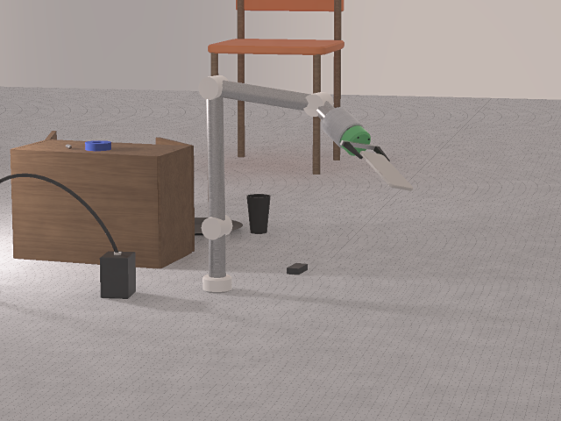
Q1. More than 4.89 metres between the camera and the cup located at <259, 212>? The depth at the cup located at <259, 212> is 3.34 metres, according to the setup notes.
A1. no

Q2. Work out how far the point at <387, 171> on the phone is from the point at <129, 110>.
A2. ~3.34 metres

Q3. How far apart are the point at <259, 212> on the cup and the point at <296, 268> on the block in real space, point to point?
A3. ~0.42 metres

